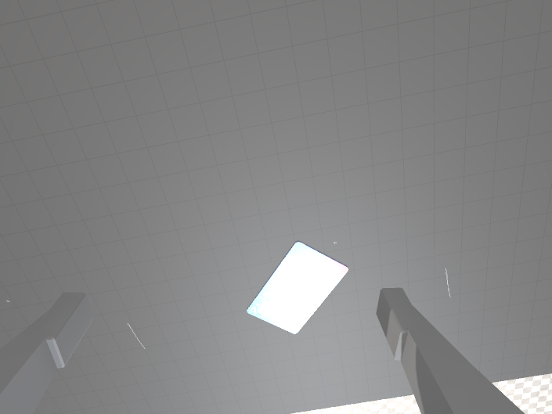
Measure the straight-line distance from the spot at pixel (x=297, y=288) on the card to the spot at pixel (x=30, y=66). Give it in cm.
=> 25.4 cm
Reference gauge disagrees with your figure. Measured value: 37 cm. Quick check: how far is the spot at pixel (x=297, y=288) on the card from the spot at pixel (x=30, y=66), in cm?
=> 37 cm
